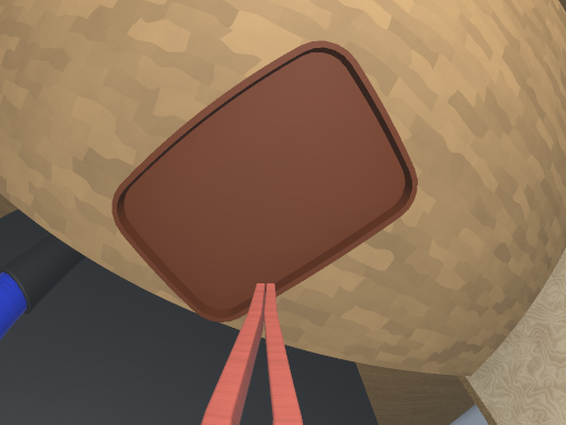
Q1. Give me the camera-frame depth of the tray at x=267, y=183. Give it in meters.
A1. 0.23m, roughly.

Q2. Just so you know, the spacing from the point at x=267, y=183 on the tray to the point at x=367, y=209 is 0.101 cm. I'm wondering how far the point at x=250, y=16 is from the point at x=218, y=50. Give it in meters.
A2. About 0.043m apart.

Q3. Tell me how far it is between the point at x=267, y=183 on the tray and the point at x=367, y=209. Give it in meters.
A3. I think there's been a mix-up: it looks like 0.101m, not 0.101 cm.

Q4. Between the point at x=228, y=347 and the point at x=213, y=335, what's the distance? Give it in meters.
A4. Roughly 0.058m.

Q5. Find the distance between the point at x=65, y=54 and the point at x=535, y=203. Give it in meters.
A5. I'd say 0.664m.

